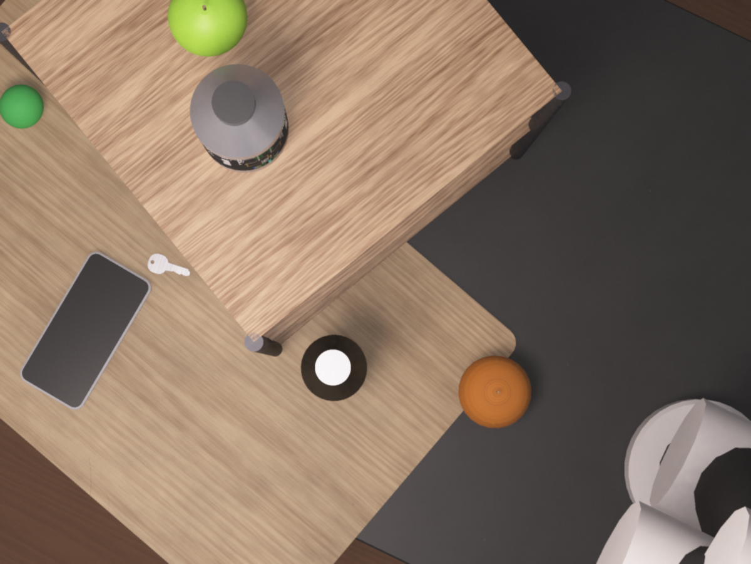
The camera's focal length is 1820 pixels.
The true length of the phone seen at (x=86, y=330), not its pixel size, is 0.14 meters.
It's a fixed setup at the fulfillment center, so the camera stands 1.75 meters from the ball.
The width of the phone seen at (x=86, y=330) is 0.07 meters.
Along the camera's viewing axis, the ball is 1.75 meters out.
